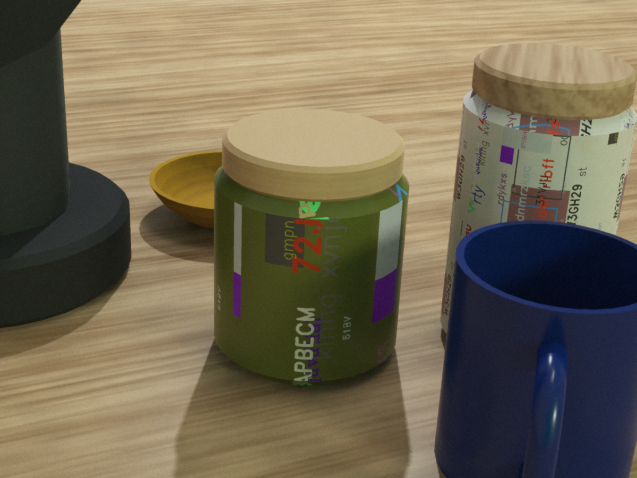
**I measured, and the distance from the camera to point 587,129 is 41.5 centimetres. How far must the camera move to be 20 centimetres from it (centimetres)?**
That comes to 21.5 centimetres.

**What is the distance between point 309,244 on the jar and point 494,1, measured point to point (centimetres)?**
85.8 centimetres

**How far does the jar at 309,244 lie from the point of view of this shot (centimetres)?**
That's 41.3 centimetres.

